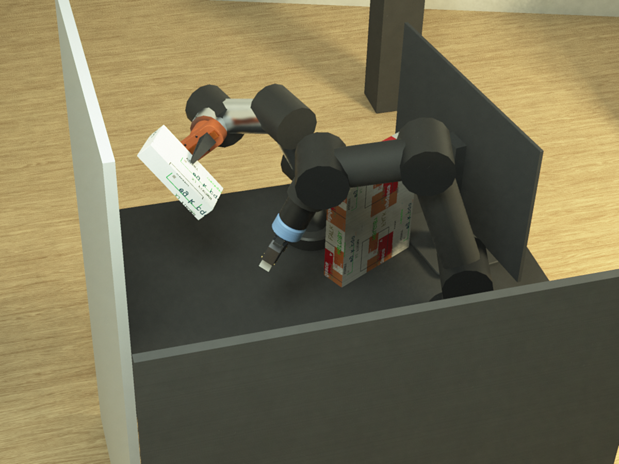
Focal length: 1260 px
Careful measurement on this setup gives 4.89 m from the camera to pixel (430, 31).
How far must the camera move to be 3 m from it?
1.89 m
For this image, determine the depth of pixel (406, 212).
2.7 m
